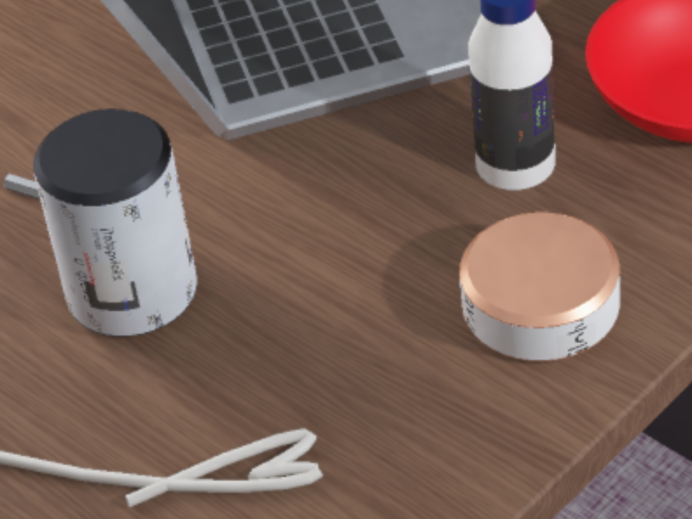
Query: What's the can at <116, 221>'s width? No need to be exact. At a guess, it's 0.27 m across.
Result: About 0.07 m.
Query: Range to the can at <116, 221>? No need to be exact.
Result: About 1.19 m from the camera.
